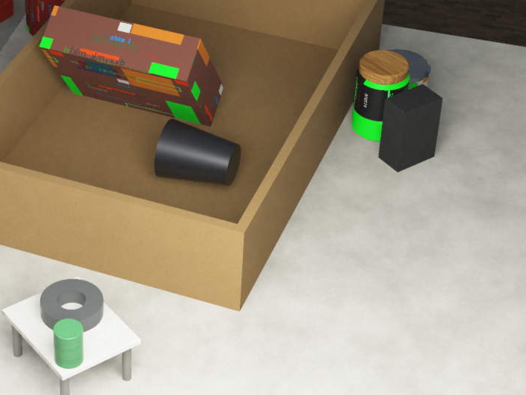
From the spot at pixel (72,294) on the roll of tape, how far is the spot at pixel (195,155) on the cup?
Roughly 0.32 metres in a straight line.
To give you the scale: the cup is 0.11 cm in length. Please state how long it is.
It looks closer to 0.11 metres, so I'd double-check that 0.11 cm.
